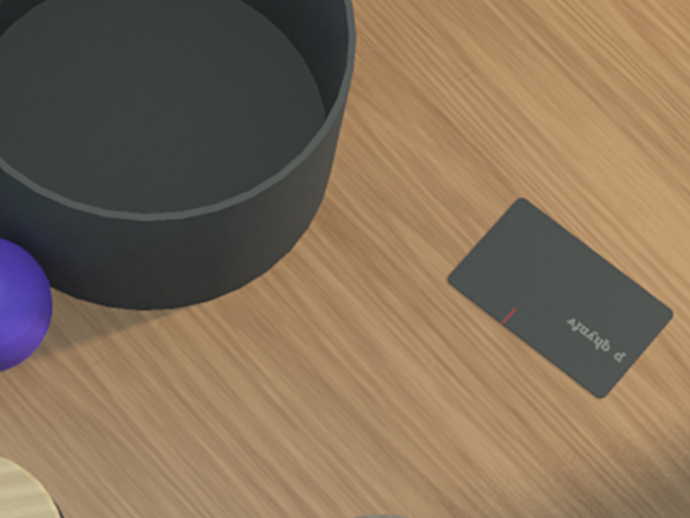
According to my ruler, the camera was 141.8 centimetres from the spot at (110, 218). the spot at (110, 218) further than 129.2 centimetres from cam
Yep.
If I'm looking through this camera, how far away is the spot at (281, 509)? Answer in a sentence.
The camera is 149 centimetres from the spot at (281, 509).
